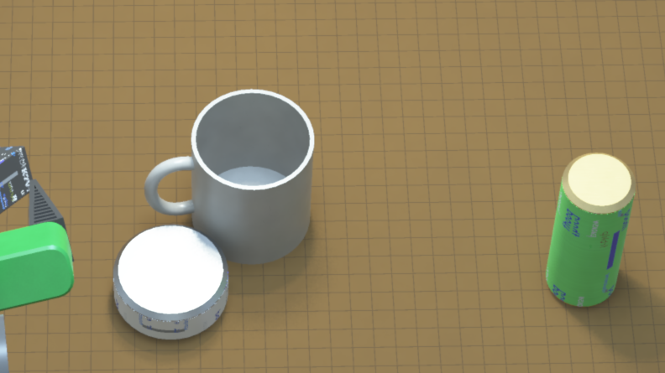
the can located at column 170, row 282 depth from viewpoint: 2.2m
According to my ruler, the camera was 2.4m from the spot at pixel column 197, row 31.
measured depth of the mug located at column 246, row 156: 2.3m
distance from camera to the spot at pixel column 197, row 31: 2.4m
